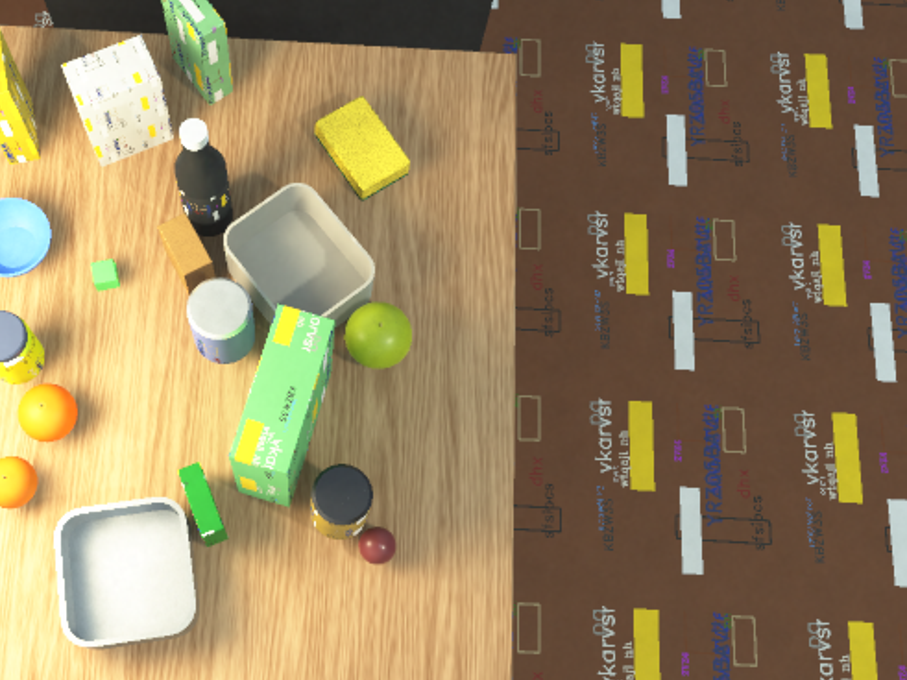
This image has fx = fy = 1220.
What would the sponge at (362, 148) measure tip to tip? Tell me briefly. Somewhere around 0.12 m.
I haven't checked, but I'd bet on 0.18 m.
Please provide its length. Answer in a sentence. It's about 0.12 m long.
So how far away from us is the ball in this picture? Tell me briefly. Estimated at 1.36 m.
